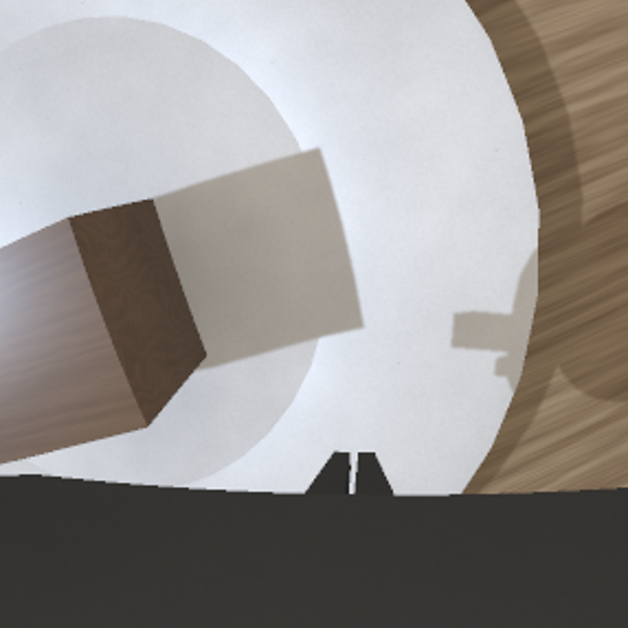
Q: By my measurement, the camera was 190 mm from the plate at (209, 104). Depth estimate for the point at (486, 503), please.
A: Depth: 73 mm.
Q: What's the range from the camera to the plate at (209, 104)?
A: 190 mm, going by the figure you gave.
